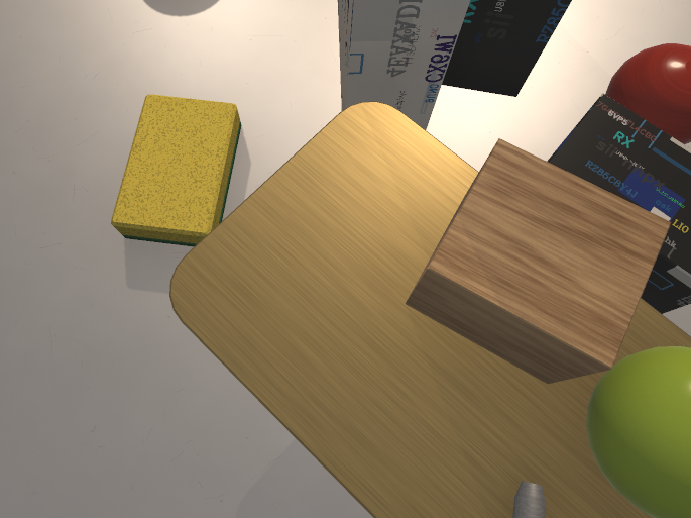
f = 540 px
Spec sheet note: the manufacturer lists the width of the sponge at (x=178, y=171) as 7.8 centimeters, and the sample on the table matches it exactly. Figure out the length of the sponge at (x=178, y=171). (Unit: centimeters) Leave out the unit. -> 11.8
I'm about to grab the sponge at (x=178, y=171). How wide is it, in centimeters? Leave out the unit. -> 7.8
